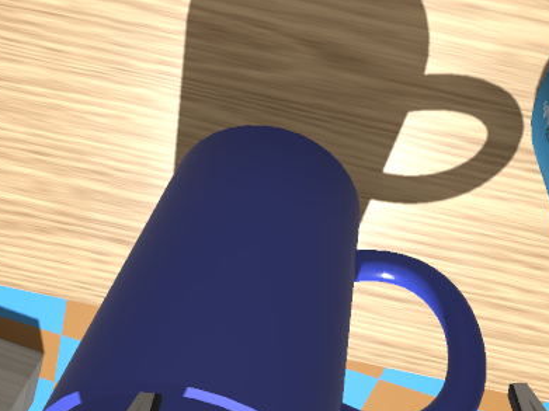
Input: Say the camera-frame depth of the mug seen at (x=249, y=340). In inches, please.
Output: 5.4 inches.
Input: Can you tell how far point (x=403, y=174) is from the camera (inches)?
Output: 8.2 inches.
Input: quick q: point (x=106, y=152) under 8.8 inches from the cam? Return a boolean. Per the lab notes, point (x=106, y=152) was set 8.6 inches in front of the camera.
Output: True.
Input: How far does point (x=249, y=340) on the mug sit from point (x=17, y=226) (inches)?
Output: 5.6 inches.
